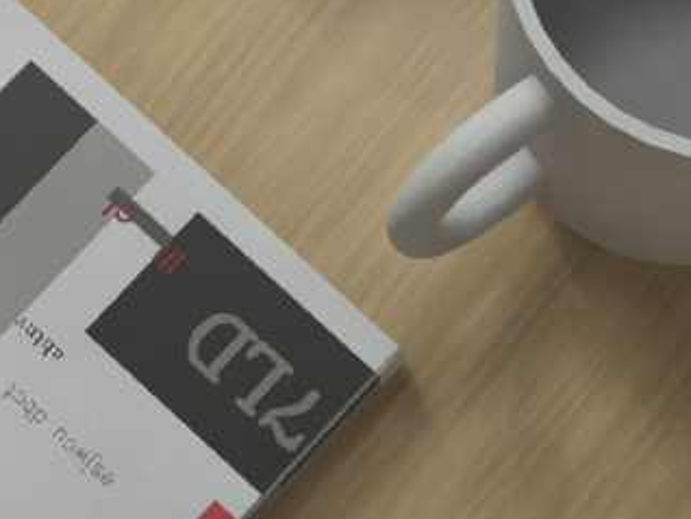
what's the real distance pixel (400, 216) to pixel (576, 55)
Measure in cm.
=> 9.4 cm
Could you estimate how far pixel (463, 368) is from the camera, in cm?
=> 49.7 cm
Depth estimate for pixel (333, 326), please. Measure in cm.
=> 48 cm
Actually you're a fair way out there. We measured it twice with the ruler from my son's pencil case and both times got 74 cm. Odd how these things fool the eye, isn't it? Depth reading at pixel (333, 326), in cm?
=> 74 cm
